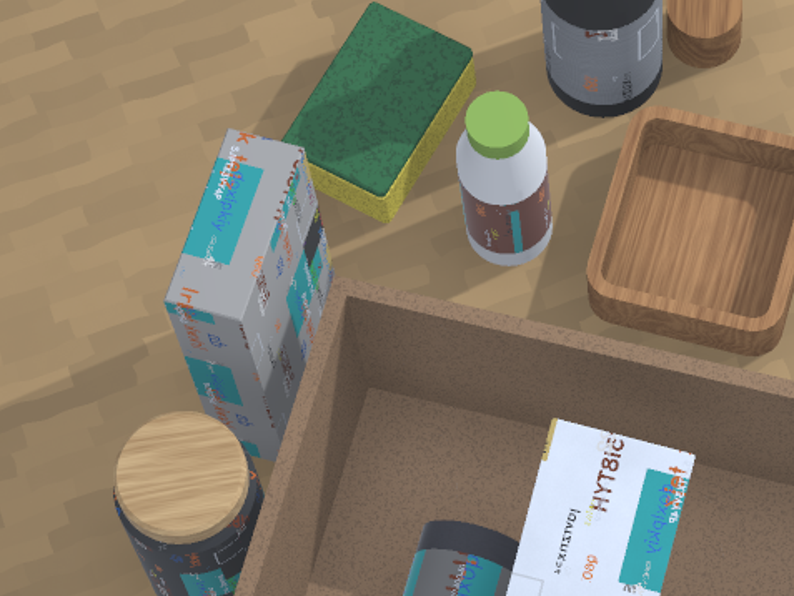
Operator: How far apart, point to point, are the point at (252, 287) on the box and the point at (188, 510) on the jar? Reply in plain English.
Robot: Around 11 cm.
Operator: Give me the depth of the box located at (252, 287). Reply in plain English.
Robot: The depth is 147 cm.
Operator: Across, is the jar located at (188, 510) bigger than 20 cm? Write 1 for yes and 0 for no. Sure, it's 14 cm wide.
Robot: 0
